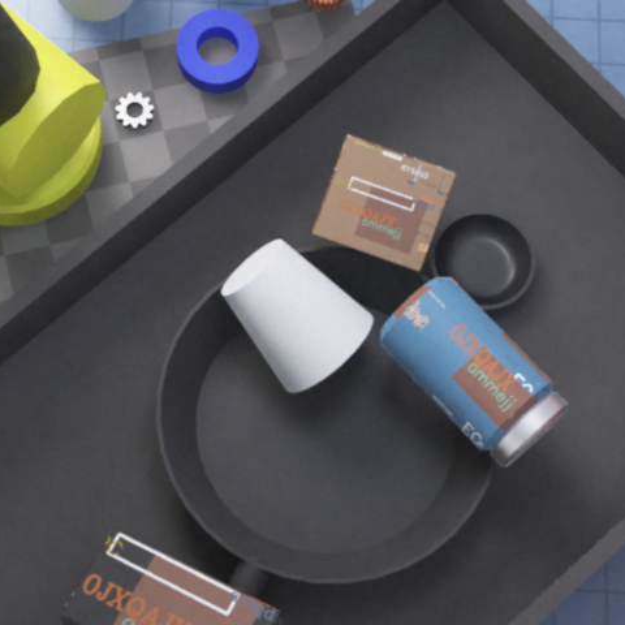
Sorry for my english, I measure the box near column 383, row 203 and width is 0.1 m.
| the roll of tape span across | 0.08 m |
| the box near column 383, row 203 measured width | 0.1 m |
